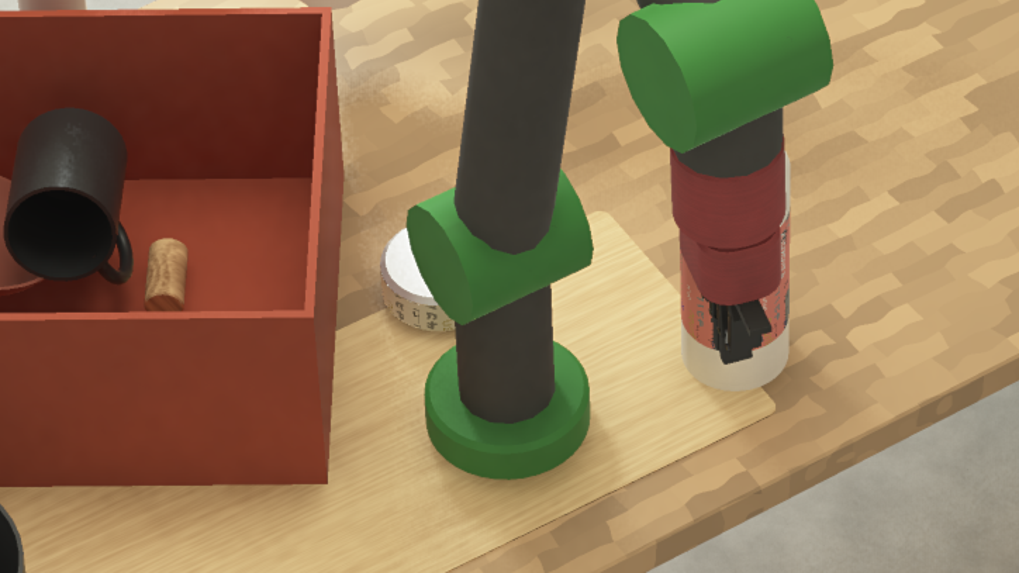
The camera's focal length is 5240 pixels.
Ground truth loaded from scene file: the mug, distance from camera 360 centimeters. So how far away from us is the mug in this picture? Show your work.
Distance from the camera = 360.0 cm (given)
Answer: 360.0 cm
